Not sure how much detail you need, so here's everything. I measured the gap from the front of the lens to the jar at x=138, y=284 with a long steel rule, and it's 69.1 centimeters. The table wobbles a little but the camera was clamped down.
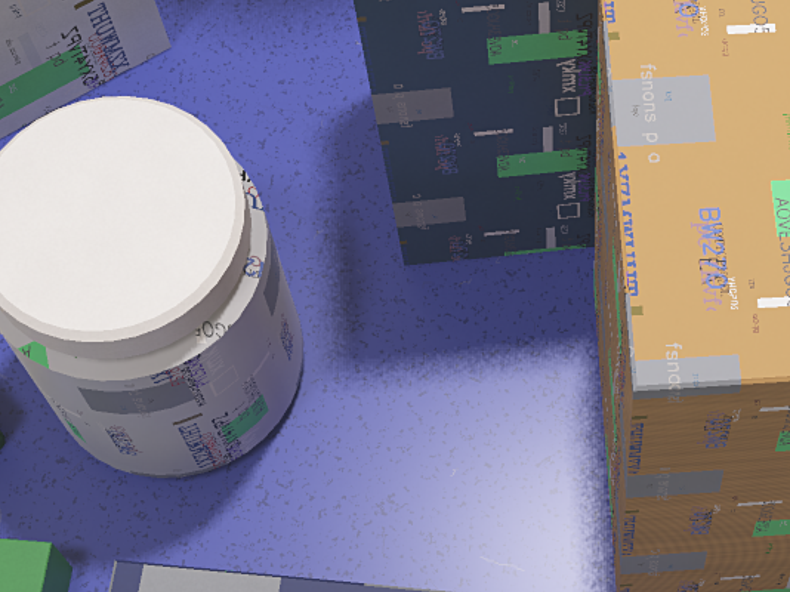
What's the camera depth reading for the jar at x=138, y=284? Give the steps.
Depth ≈ 69.1 cm (given)
No estimate is needed, so the answer is 69.1 cm.
